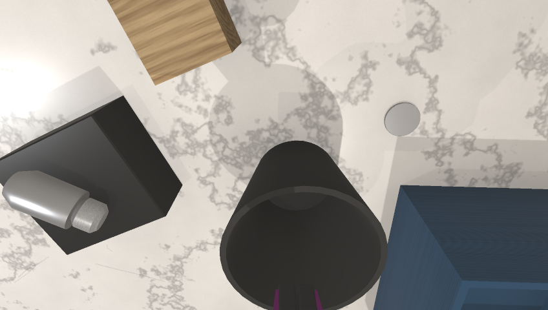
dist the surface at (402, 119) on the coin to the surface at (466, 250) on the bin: 8.1 centimeters
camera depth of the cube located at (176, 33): 14.5 centimeters
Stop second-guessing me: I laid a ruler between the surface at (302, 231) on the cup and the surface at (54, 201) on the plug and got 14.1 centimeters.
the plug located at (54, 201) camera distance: 16.5 centimeters
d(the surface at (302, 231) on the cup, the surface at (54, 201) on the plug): 14.1 centimeters
